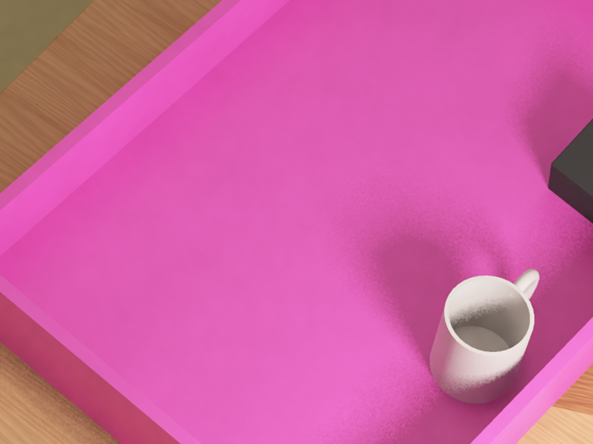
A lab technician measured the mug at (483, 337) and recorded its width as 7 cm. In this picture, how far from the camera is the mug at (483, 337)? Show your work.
Physical size ≈ 7.0 cm (your figure)
Endpoints: (441, 318), (526, 344)
Size in the image = √((526 − 441)² + (344 − 318)²) = 89 px
Focal length ≈ 3090 px
Distance = focal length × physical size ÷ size in the image = 3090 × 7.0 ÷ 89 = 243.0 cm
